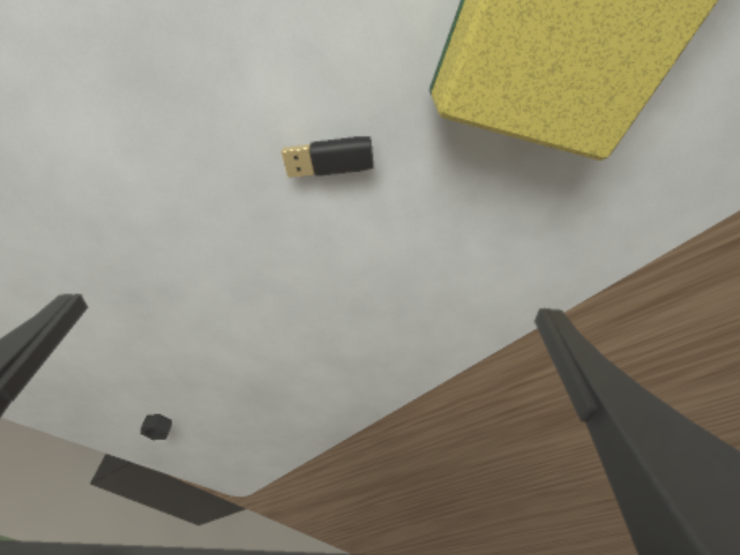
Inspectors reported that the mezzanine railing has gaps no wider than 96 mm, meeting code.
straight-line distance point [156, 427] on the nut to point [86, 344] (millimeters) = 86
